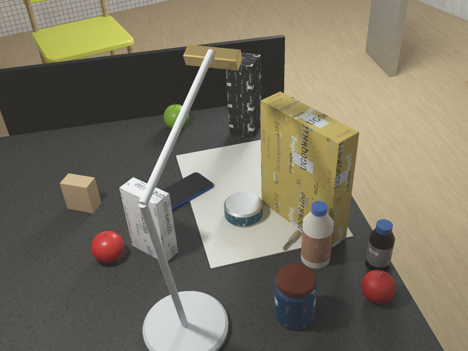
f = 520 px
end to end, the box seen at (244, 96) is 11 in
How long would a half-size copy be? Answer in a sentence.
That comes to 5.5 in.
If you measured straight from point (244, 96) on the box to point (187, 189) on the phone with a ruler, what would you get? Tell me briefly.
Straight line: 14.3 in.
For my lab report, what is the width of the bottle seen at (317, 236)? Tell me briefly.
2.8 in wide.
